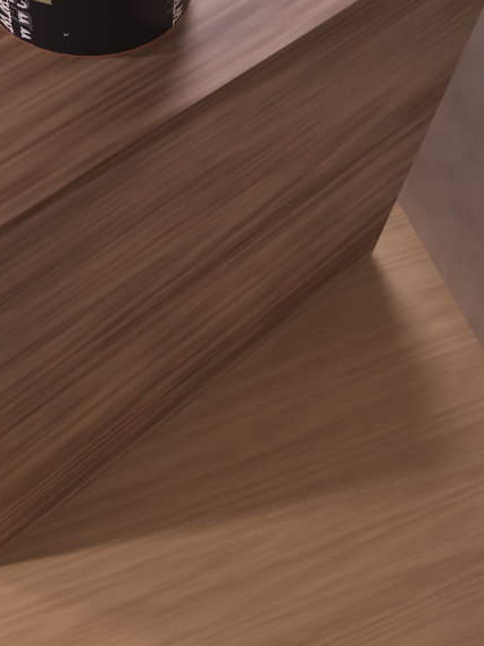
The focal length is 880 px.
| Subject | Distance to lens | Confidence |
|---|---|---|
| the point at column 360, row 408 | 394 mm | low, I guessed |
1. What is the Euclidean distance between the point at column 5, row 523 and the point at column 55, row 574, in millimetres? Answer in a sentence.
In the real scene, the point at column 5, row 523 and the point at column 55, row 574 are separated by 57 mm, point to point.
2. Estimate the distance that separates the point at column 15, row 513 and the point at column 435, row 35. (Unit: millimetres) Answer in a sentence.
From the point at column 15, row 513 to the point at column 435, row 35 it is 322 mm.
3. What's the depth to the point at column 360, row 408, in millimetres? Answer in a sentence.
The scene depth at the point at column 360, row 408 is 577 mm.
